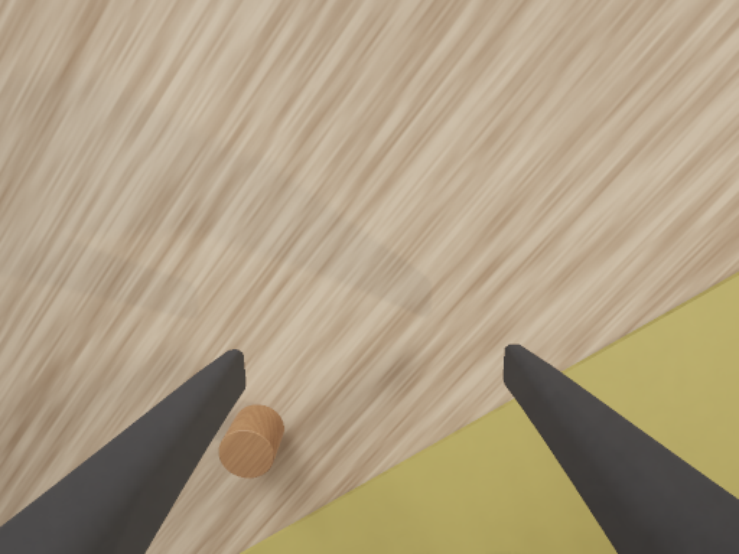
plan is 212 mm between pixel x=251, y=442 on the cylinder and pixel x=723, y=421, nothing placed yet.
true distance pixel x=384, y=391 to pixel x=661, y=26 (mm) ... 183
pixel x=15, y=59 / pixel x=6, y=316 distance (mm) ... 110
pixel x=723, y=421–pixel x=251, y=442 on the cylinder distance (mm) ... 214
